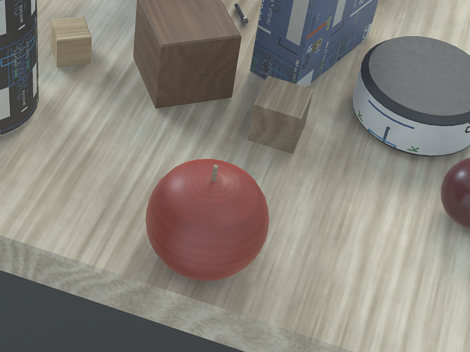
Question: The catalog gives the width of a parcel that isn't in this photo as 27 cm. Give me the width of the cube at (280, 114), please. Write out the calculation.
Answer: Distance from the camera ≈ 62.0 cm
Edge pixels: (253, 106), (305, 122)
Size in pixels = sqrt((305 - 253)^2 + (122 - 106)^2) = 54 px
Focal length ≈ 1030 px
True size = distance from the camera * size in pixels / focal length = 62.0 * 54 / 1030 = 3.3 cm
